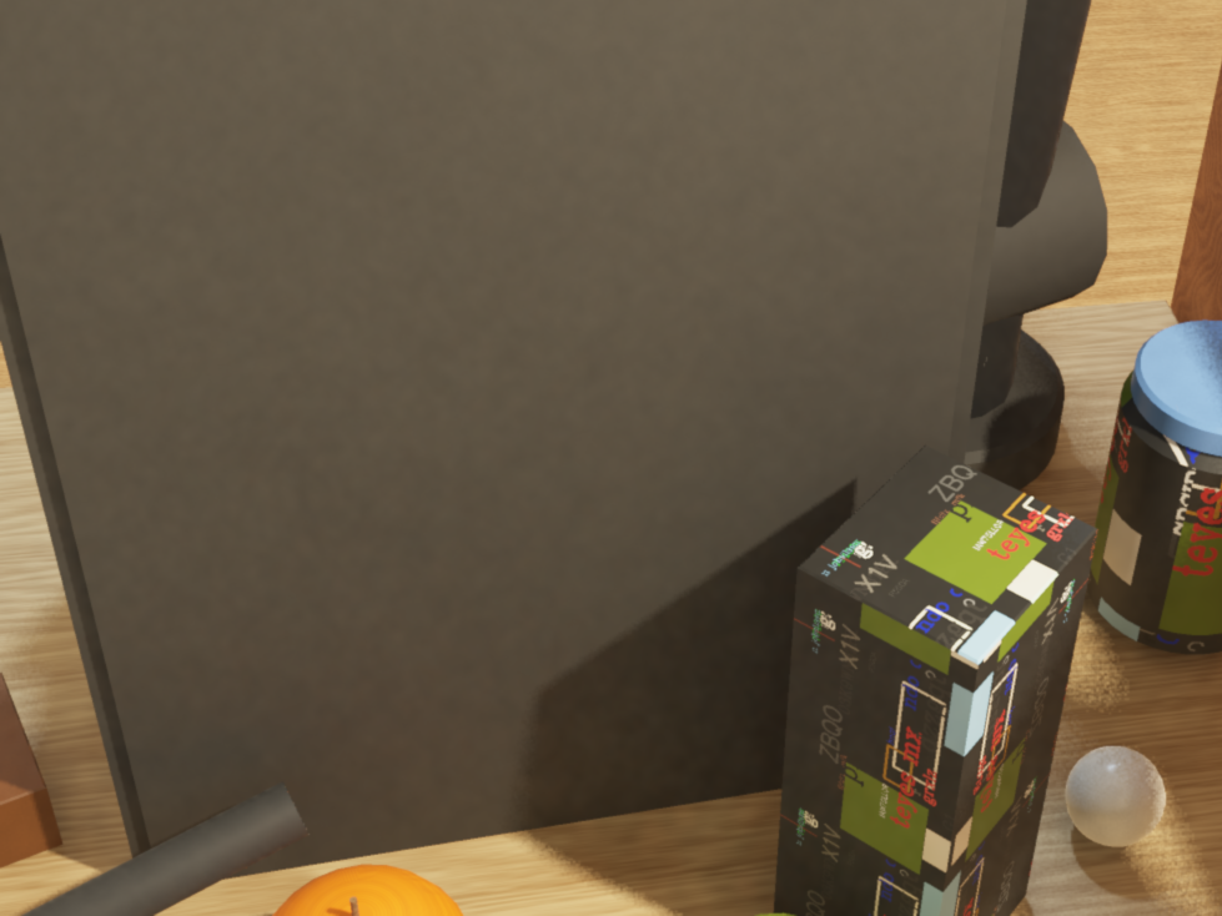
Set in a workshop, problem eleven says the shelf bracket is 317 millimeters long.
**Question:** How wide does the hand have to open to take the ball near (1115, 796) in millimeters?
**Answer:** 39 millimeters.

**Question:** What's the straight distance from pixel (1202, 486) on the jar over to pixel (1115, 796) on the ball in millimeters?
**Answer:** 134 millimeters.

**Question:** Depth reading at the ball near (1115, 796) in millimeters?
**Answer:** 791 millimeters.

